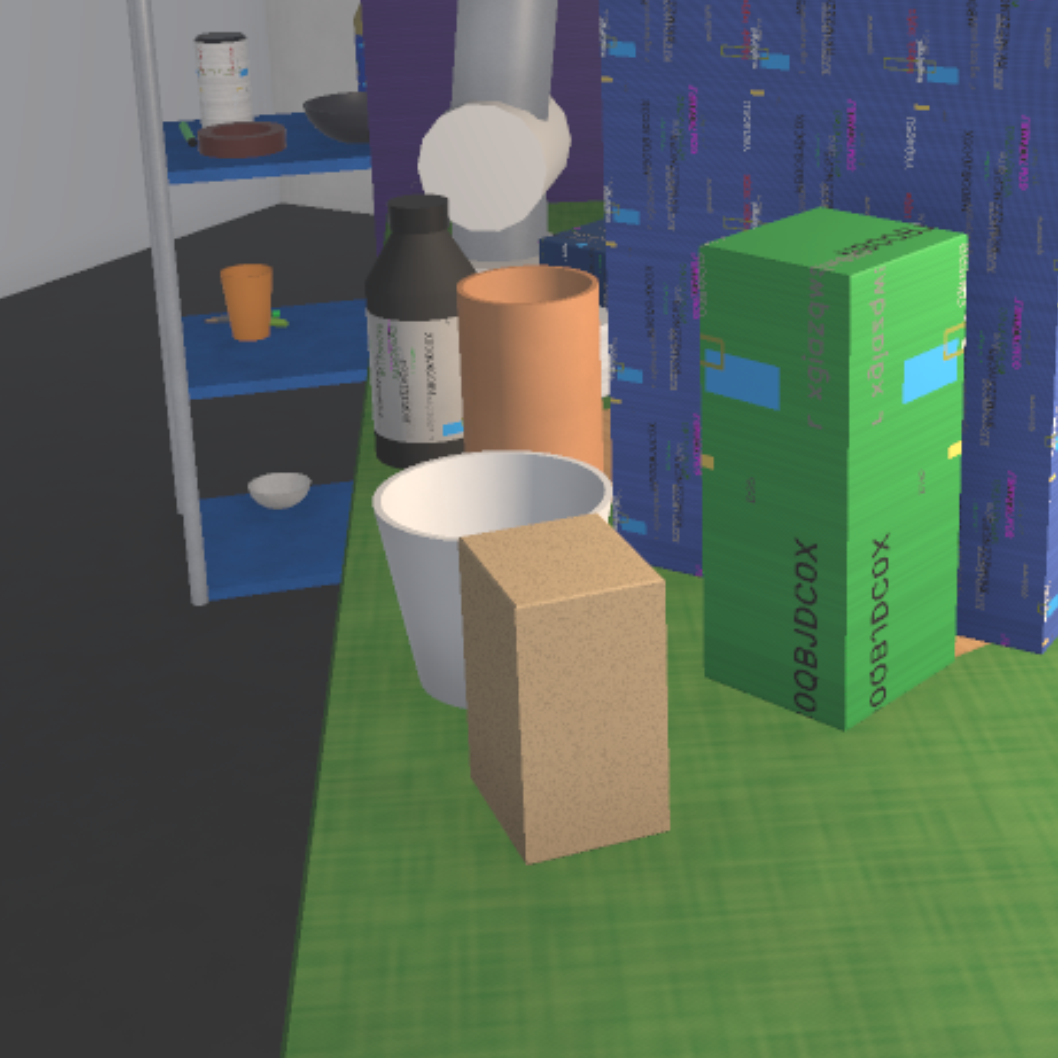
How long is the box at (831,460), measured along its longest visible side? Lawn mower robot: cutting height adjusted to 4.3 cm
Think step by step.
Distance ≈ 73.6 cm
Opposite edges: (819, 721), (835, 211)
Span in pixels = √((835 − 819)² + (721 − 211)²) = 510 px
Focal length ≈ 1970 px
Actual span = distance × span in pixels ÷ focal length = 73.6 × 510 ÷ 1970 = 19.1 cm
